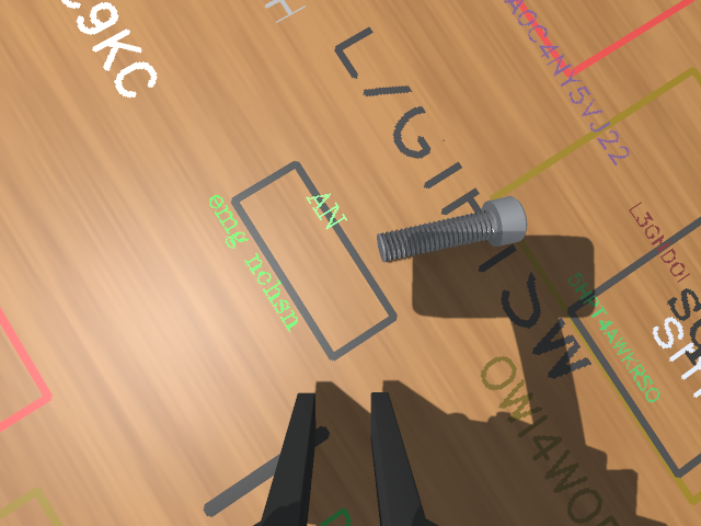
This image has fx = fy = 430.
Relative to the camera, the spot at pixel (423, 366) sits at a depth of 14.4cm.
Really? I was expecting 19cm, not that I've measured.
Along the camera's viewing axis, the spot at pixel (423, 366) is 14.4cm out.
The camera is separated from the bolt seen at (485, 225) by 13.8cm.
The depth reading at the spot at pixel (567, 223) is 15.2cm.
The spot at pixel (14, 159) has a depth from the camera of 14.2cm.
